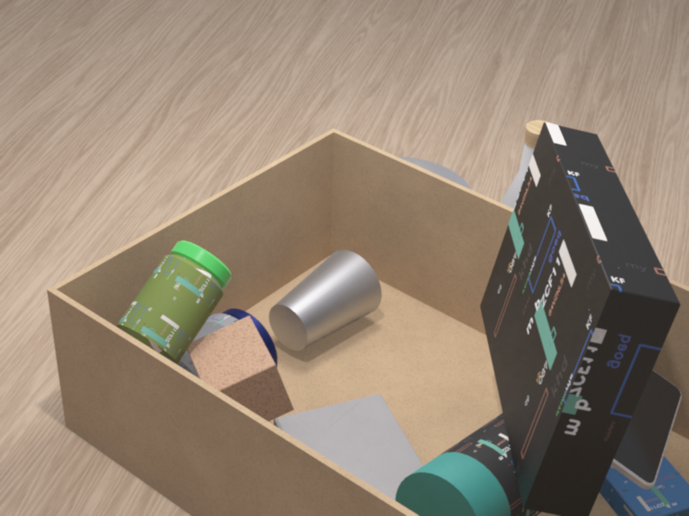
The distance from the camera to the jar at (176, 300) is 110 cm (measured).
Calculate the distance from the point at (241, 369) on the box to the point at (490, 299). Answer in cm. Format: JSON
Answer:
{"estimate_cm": 25}
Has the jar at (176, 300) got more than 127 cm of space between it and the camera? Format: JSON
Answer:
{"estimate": false}
